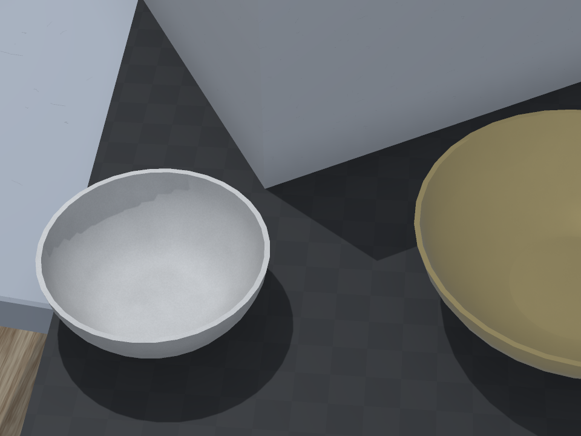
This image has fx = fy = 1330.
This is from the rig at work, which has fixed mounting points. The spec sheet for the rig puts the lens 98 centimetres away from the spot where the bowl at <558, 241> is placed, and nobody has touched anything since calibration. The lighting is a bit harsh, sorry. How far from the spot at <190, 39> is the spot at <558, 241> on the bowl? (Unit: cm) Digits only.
34.1
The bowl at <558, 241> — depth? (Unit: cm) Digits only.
98
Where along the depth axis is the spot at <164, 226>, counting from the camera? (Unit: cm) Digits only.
97.5
